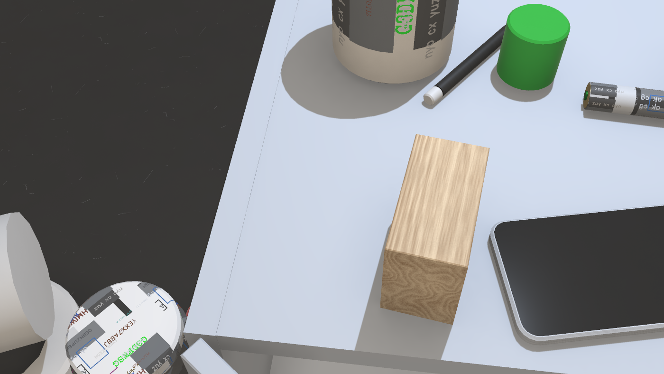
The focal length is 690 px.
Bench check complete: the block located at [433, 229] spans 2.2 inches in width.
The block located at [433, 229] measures 2.2 inches across.
